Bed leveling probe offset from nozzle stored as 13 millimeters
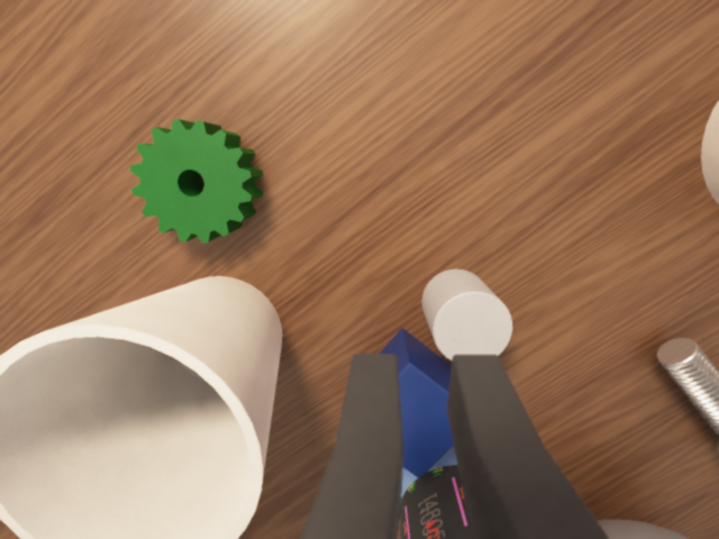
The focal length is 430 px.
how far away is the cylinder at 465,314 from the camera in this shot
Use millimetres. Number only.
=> 154
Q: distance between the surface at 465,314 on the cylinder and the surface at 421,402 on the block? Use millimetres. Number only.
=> 37
